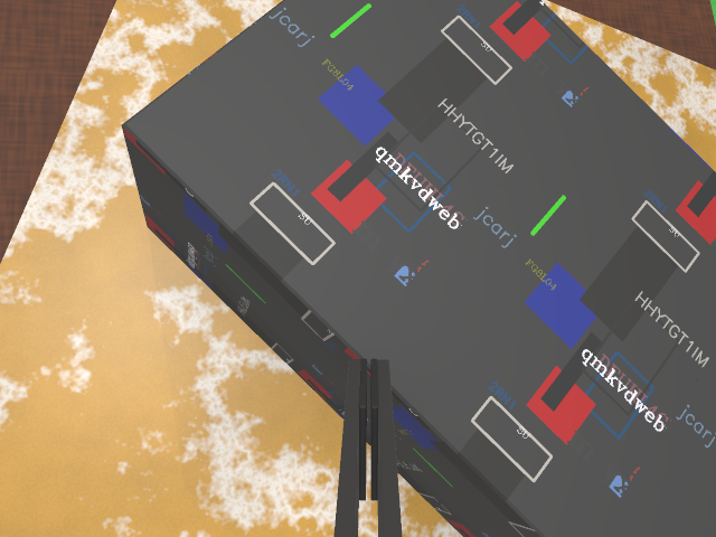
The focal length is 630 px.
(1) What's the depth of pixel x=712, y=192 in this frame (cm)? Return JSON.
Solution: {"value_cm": 21}
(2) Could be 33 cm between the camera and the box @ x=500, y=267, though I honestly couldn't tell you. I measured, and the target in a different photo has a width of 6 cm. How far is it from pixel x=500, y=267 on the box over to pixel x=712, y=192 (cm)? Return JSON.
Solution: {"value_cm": 8}
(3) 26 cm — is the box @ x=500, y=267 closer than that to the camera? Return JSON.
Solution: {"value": true}
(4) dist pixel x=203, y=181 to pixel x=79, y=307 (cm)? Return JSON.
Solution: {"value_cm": 11}
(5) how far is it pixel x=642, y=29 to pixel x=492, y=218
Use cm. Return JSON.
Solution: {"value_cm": 23}
